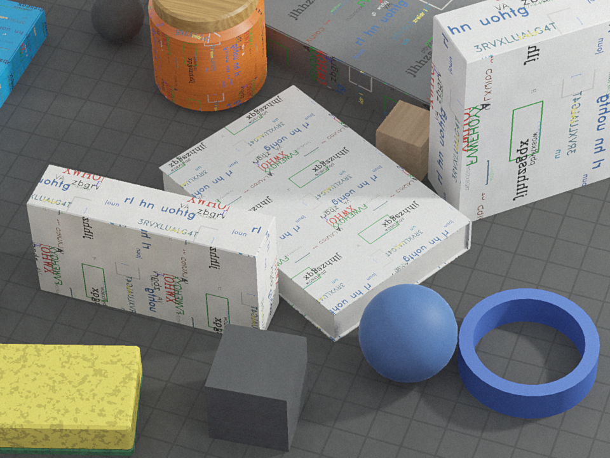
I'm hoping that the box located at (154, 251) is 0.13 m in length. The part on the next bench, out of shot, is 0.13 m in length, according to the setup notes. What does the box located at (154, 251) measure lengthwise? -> 0.17 m.
